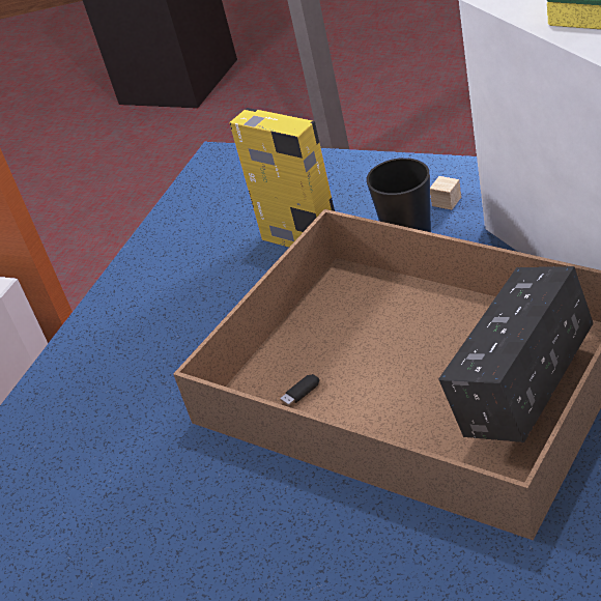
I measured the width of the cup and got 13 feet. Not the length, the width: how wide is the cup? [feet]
I think there's been a mix-up: it looks like 0.2 feet, not 13 feet.

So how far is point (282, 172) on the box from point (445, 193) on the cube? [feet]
0.7 feet.

